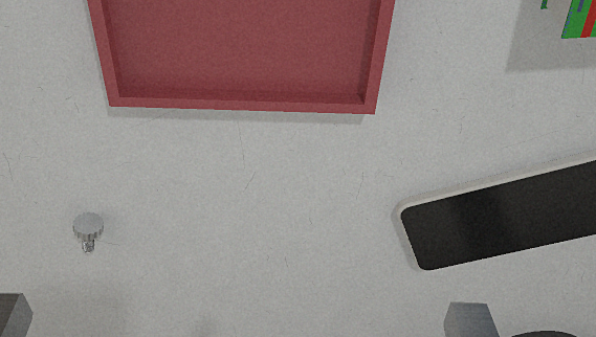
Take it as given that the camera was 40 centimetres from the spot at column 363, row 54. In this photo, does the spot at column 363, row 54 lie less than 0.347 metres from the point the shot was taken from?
no
